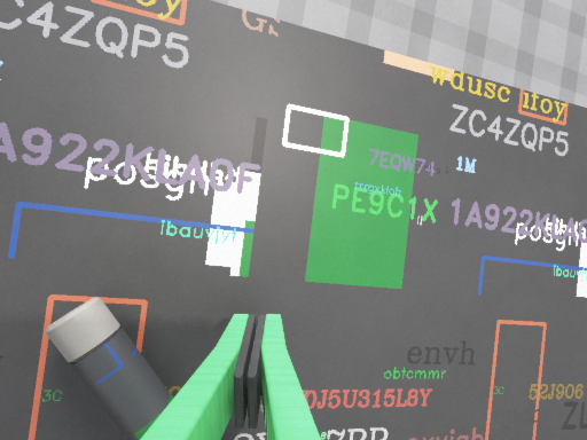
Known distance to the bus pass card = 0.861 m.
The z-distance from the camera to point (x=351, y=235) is 0.128 m.
